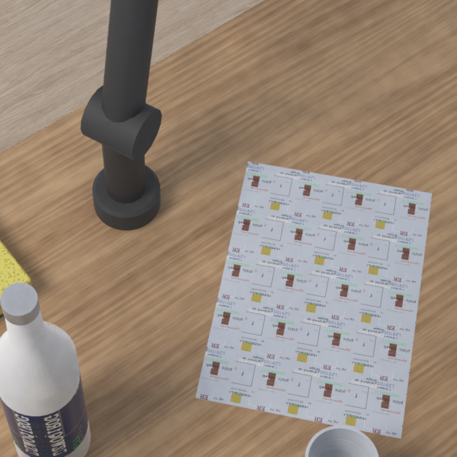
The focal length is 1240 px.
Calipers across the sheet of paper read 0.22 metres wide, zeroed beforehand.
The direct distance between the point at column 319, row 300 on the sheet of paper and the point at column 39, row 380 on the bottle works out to 0.403 metres.
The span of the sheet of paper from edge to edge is 0.22 metres.
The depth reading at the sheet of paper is 1.391 metres.
